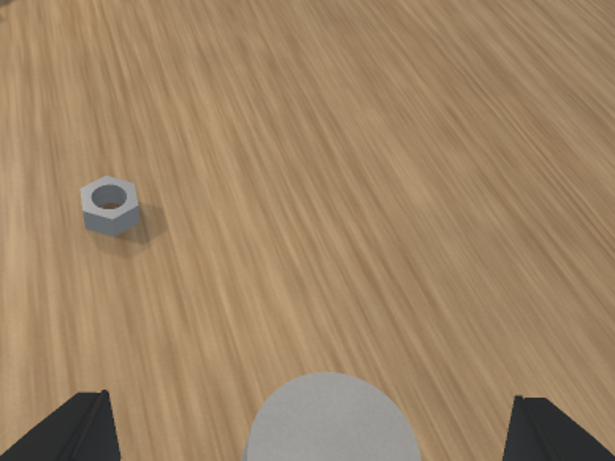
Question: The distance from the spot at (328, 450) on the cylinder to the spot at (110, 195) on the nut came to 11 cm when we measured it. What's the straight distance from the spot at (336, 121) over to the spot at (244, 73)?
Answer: 4.4 cm

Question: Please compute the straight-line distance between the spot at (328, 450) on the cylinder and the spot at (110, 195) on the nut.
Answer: 11 cm

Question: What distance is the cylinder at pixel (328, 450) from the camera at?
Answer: 9.8 cm

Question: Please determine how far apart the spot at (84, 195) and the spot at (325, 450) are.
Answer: 10.7 cm

